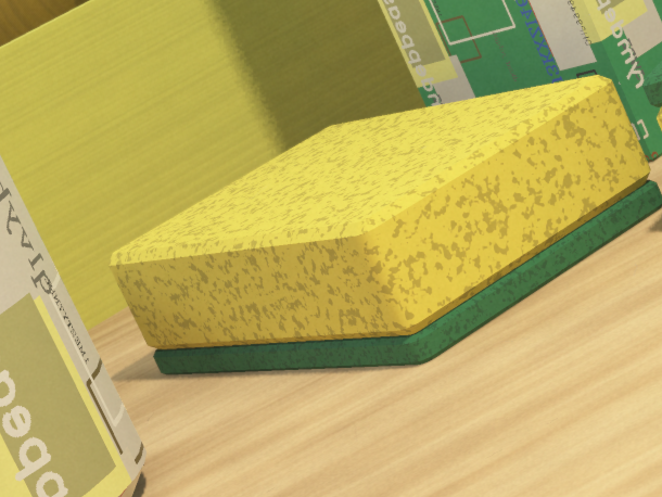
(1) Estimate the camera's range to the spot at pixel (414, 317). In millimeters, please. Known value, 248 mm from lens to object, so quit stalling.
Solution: 248 mm
